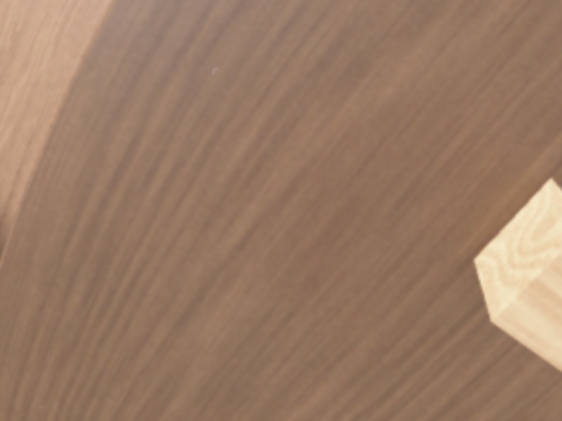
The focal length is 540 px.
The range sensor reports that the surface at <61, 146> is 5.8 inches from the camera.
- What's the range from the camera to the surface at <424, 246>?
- 5.4 inches
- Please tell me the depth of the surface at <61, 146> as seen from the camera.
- 5.8 inches
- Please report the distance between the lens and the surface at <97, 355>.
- 6.9 inches
